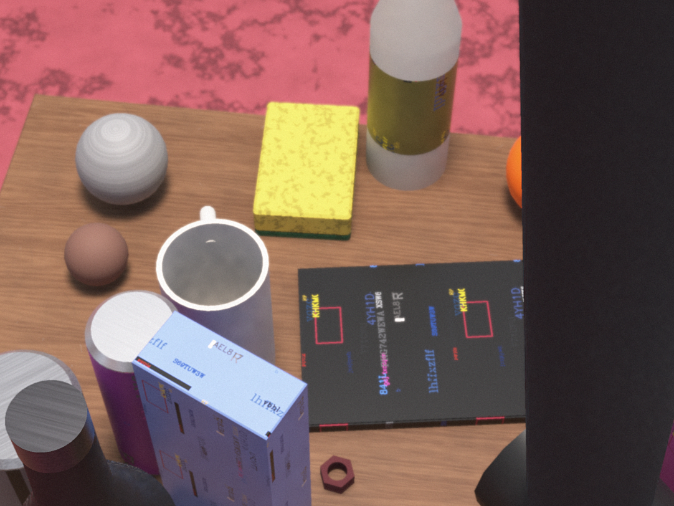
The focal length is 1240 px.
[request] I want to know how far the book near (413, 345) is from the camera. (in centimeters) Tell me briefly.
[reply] The camera is 81.5 cm from the book near (413, 345).
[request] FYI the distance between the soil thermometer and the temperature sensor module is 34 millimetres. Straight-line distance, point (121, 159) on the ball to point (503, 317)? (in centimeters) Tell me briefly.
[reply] 28 cm or so.
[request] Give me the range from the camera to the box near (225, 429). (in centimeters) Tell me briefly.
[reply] Approximately 61.8 cm.
